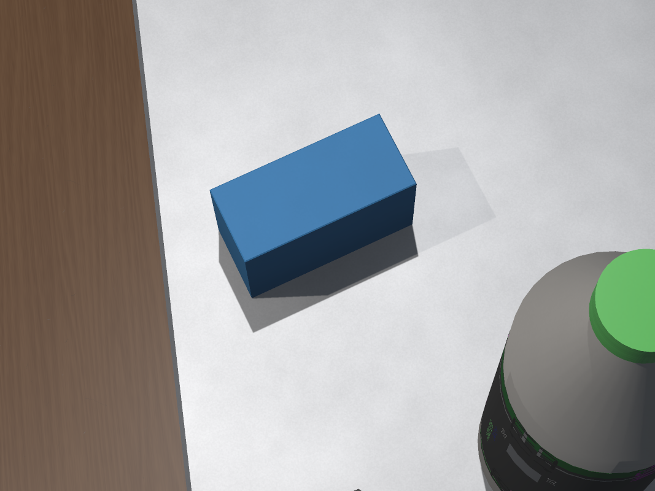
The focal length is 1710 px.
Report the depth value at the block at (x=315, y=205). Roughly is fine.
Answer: 64 cm
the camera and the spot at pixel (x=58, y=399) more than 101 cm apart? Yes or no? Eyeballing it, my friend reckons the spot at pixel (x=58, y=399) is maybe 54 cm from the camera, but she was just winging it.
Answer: yes
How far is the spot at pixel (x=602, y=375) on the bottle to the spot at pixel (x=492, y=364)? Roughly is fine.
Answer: 17 cm
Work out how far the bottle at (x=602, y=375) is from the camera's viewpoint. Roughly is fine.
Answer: 50 cm
